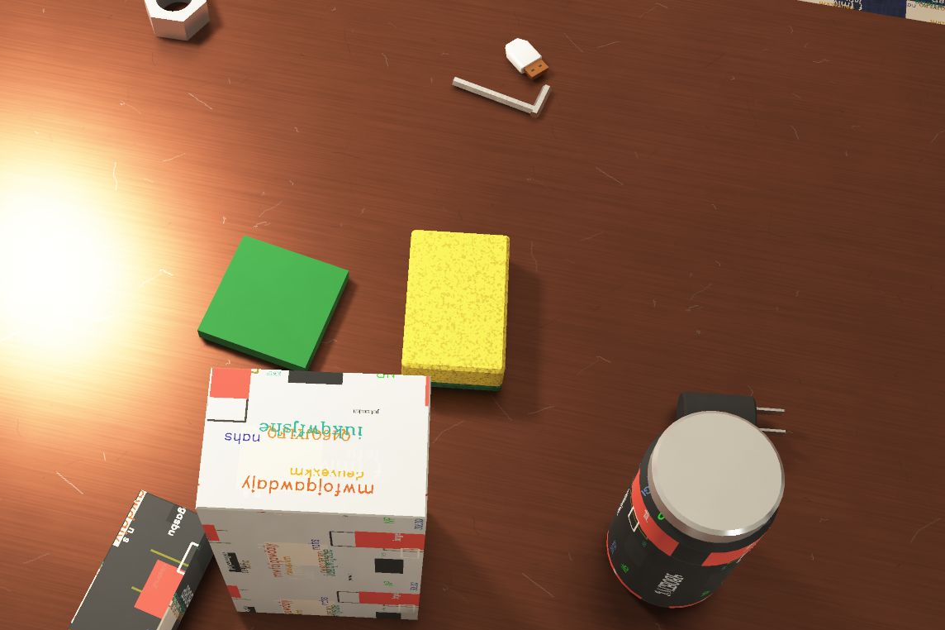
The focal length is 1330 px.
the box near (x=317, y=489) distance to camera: 0.569 m.
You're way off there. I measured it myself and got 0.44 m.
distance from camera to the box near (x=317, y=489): 0.44 m.
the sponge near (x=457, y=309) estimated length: 0.072 m.
